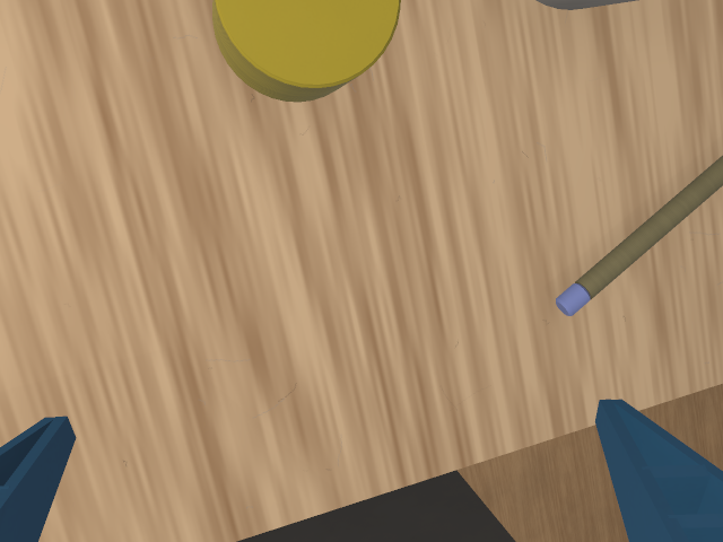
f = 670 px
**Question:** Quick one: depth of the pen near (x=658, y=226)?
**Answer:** Roughly 26.8 cm

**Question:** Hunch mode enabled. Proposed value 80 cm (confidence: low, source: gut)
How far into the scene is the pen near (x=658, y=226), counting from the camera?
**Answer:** Roughly 26.8 cm

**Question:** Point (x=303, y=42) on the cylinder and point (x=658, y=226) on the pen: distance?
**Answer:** Roughly 16.3 cm

